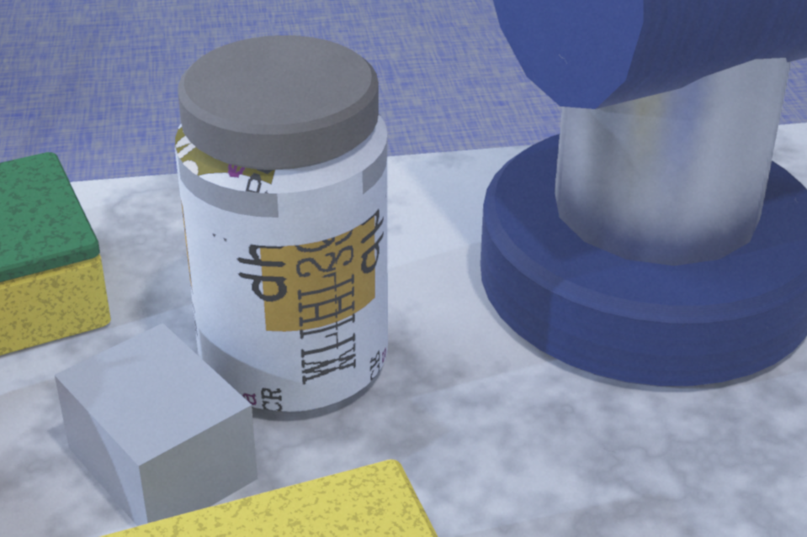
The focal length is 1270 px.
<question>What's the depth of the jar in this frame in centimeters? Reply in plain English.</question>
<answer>Maybe 36.8cm.</answer>
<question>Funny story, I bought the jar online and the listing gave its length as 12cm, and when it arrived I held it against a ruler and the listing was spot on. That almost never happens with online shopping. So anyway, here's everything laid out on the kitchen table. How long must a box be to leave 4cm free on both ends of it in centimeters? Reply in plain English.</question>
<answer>That would be 20cm.</answer>
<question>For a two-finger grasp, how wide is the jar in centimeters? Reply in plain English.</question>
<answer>6.2cm</answer>
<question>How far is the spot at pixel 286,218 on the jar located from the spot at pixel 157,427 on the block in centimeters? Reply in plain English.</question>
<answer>I get 7.1cm.</answer>
